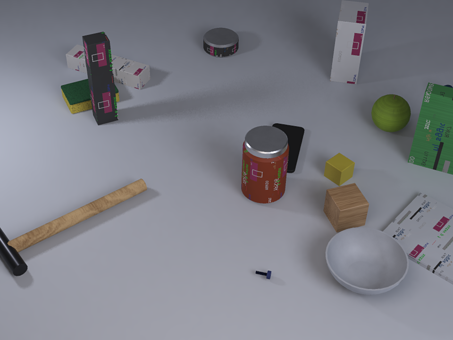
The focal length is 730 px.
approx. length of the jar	0.5 ft
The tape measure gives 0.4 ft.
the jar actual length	0.4 ft
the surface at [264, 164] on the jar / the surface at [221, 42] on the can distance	1.4 ft
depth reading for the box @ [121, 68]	4.5 ft
